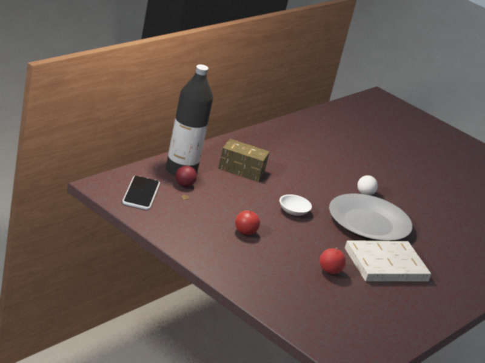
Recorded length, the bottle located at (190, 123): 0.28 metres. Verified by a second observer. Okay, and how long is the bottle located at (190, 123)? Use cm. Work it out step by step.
True size = 28.0 cm (given)
Answer: 28.0 cm
